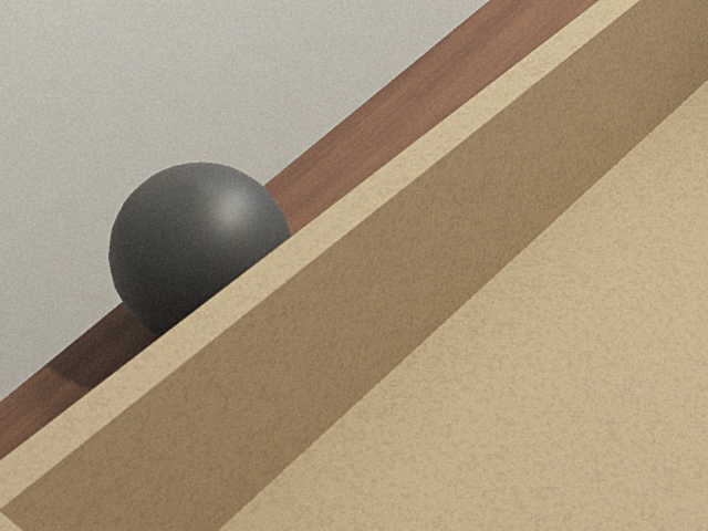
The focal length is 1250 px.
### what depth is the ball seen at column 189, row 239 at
14.1 inches

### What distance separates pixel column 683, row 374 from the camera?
15.2 inches

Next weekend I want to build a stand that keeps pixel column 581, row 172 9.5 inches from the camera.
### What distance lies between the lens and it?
17.2 inches

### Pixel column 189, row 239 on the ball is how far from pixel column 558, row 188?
5.4 inches

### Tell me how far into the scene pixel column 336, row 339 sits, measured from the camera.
13.7 inches

